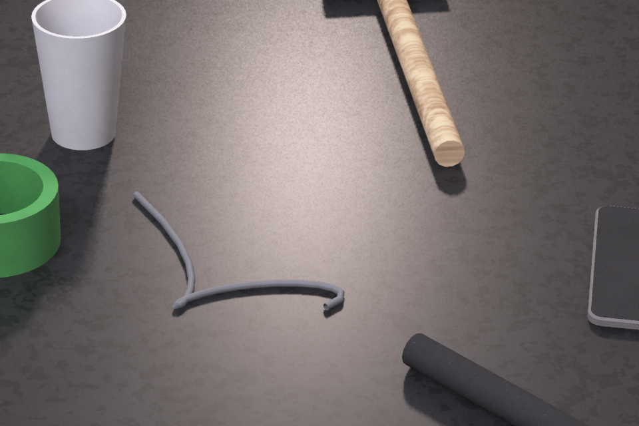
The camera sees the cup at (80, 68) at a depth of 1.84 m.
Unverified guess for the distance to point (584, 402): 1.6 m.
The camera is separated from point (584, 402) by 1.63 m.
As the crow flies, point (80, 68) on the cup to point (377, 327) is 0.33 m.
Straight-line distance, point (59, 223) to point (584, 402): 0.43 m.
